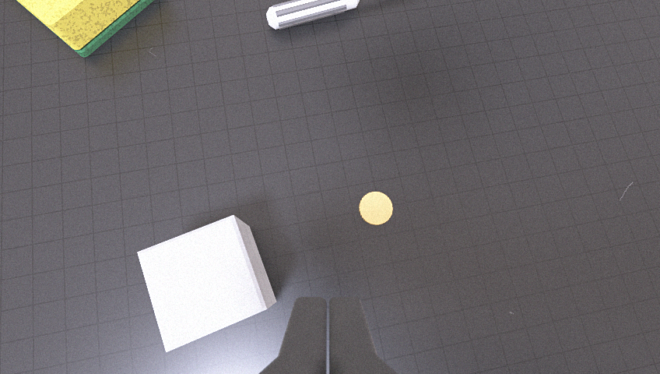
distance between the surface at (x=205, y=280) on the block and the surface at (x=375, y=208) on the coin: 9 centimetres.
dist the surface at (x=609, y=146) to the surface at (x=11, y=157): 34 centimetres.
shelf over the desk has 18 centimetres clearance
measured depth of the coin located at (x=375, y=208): 19 centimetres.
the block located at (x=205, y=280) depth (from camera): 14 centimetres.
